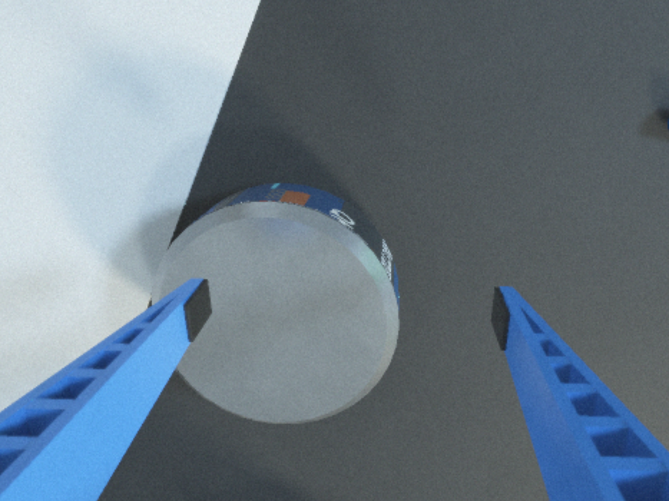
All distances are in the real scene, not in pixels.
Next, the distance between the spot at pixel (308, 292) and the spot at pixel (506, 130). 0.089 metres.
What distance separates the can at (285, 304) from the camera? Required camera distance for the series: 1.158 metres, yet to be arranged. 0.174 metres.
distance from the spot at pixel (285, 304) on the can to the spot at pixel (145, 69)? 0.094 metres.
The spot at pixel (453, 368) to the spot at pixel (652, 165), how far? 0.109 metres.
